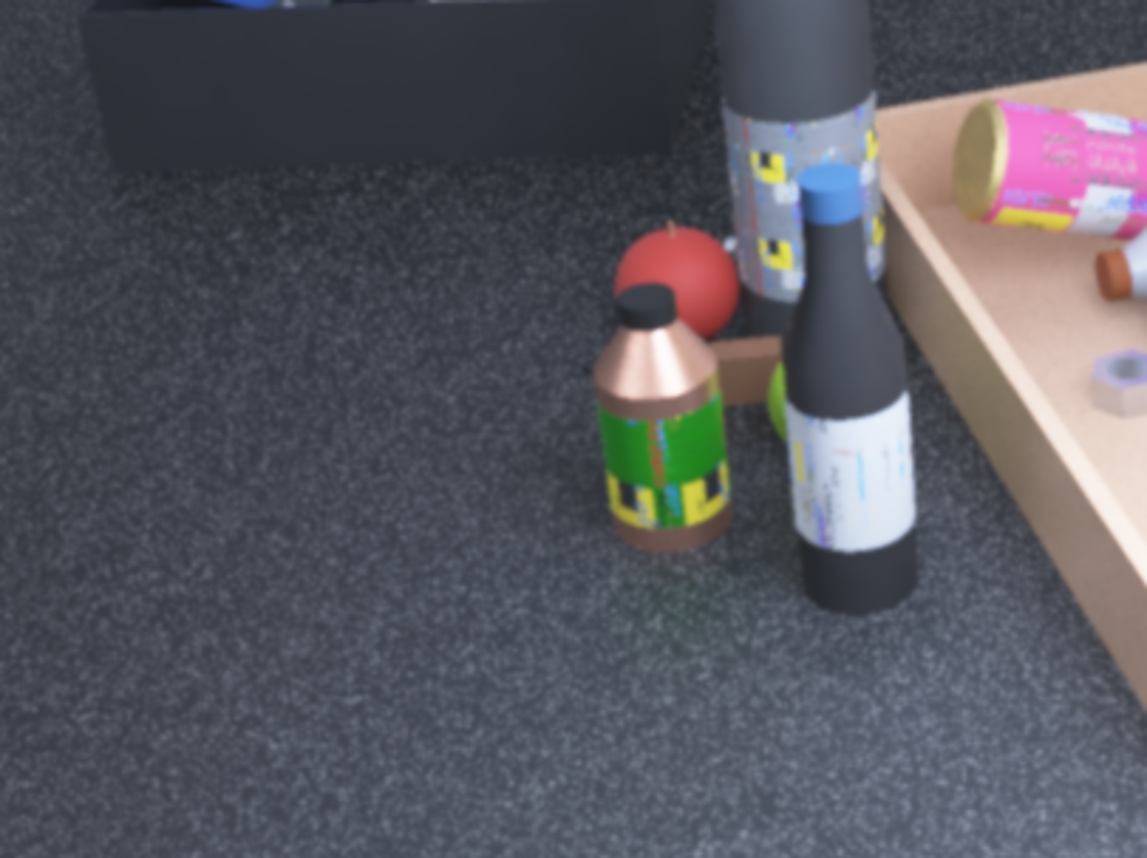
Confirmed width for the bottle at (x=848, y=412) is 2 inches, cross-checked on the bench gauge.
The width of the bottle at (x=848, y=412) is 2 inches.
